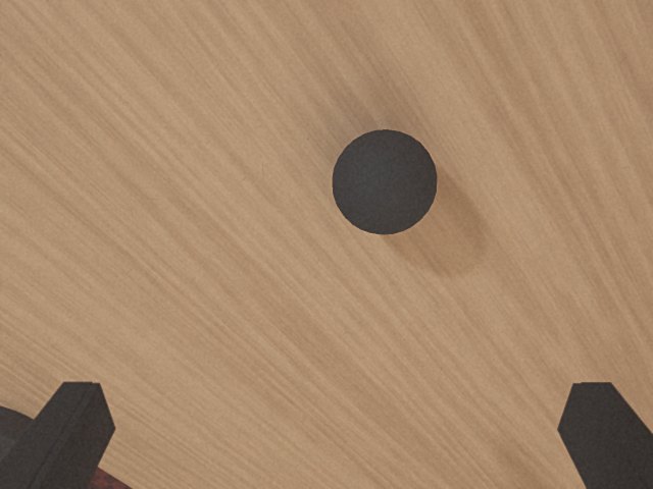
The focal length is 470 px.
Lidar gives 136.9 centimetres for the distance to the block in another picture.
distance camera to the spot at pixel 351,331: 25.8 centimetres
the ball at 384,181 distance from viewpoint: 17.1 centimetres
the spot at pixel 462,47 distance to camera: 18.7 centimetres
